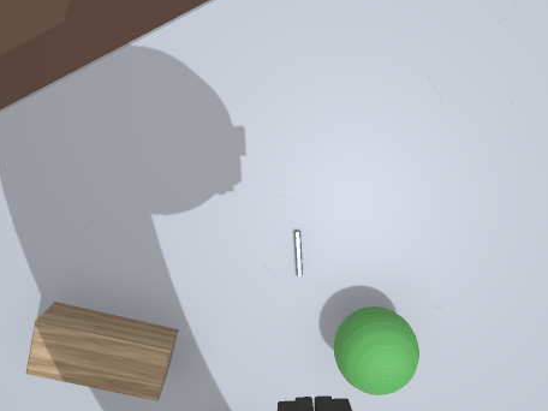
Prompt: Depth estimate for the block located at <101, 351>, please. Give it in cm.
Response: 28.6

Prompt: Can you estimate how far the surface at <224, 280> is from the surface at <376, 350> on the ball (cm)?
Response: 11.4

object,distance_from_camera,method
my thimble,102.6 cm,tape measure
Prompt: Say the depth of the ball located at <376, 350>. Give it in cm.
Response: 26.6

